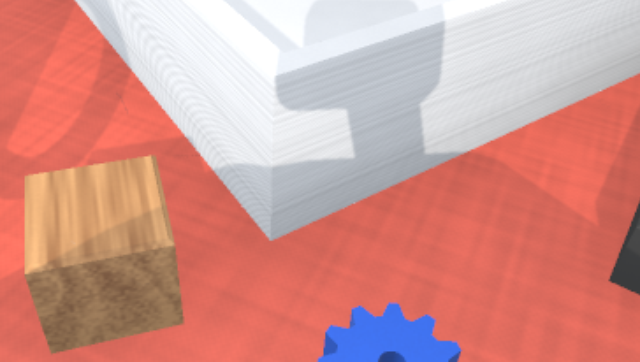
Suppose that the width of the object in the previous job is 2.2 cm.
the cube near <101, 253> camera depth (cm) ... 13.8
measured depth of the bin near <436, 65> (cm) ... 17.9
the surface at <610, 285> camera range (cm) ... 17.9
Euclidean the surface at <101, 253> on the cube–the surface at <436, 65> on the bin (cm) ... 9.8
